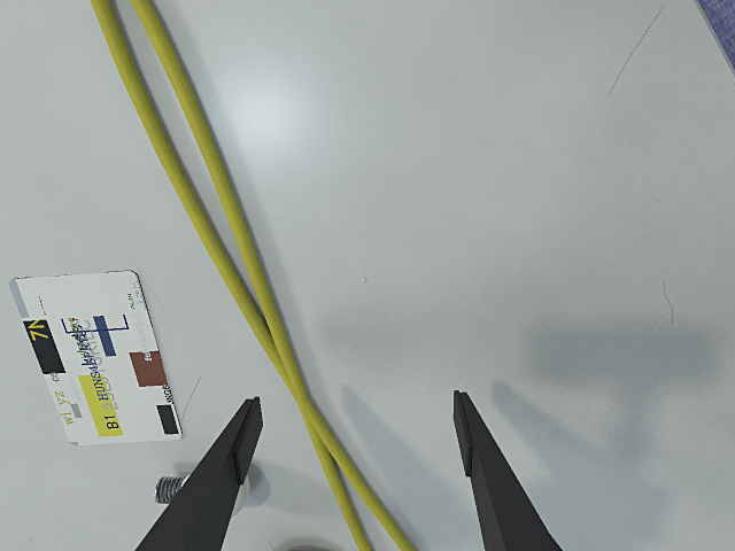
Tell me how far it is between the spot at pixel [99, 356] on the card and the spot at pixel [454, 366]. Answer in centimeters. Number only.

15.6

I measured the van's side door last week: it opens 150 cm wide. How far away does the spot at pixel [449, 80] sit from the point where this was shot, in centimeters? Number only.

18.2

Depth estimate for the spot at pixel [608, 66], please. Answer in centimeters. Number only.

17.7

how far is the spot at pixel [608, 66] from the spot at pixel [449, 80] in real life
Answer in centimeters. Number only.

5.6

